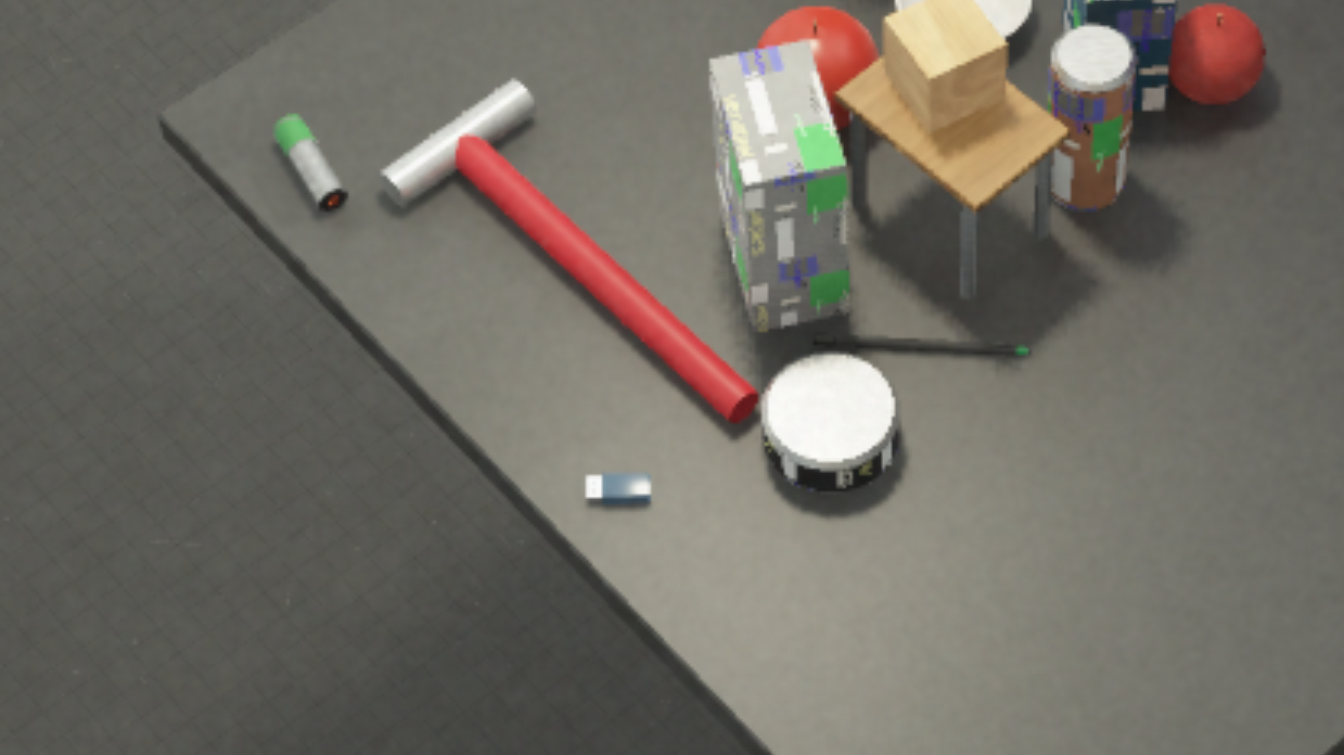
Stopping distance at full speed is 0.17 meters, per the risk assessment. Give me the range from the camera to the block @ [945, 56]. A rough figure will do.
2 meters
